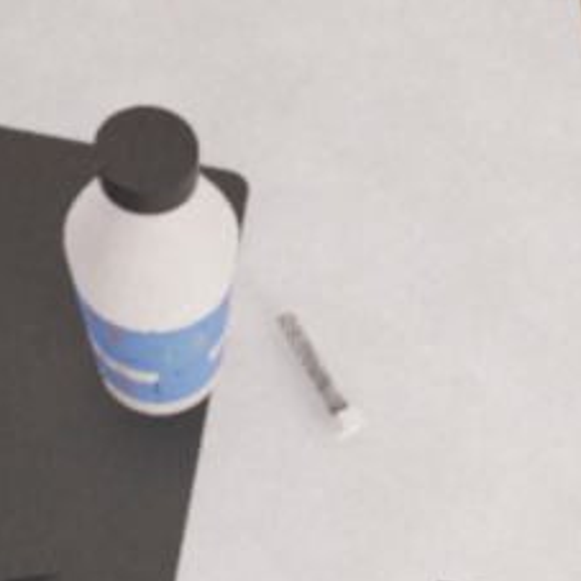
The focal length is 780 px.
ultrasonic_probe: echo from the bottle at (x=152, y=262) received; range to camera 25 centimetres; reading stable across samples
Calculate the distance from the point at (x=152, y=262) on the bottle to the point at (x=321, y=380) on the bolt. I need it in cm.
15 centimetres.
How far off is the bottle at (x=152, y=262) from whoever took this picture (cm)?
25 centimetres.
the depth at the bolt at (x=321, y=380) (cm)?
37 centimetres.
